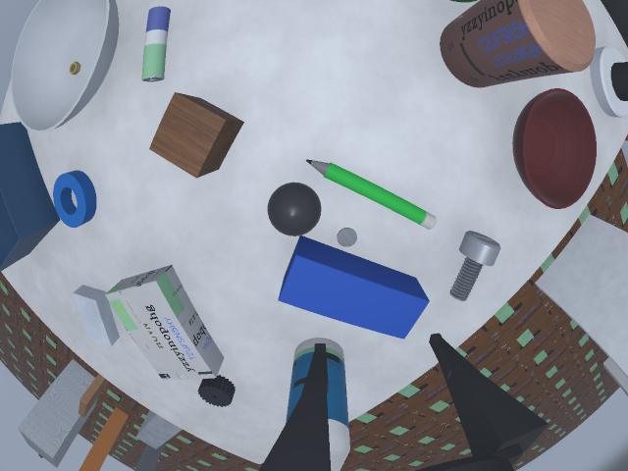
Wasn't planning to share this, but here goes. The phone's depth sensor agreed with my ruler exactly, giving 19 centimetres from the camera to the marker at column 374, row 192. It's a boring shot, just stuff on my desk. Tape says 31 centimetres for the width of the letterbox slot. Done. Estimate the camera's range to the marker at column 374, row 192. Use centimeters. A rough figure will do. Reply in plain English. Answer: That's 19 centimetres.
